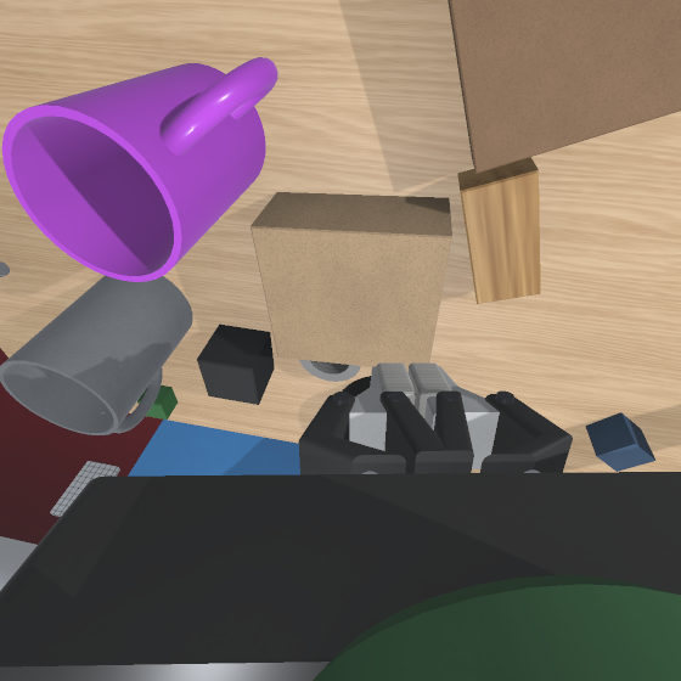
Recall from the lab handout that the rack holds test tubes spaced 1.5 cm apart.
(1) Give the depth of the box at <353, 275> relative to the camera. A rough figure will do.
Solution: about 20 cm
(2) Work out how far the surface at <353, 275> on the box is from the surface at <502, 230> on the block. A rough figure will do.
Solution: about 8 cm
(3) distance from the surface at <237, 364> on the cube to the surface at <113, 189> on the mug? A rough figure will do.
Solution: about 14 cm
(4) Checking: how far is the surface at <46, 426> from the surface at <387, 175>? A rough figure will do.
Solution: about 253 cm
